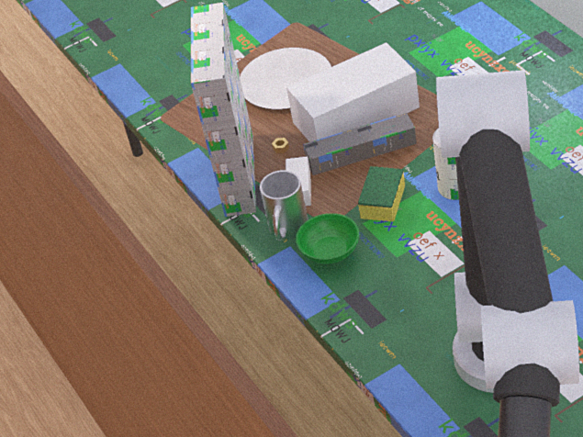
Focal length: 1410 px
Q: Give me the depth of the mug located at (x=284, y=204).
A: About 2.3 metres
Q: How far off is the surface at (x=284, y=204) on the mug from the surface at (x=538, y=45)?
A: About 0.64 metres
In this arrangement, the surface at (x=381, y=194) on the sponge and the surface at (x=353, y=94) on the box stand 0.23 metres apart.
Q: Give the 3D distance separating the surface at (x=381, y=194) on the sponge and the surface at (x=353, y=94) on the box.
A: 0.23 metres
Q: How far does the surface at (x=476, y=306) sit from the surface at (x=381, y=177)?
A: About 0.47 metres
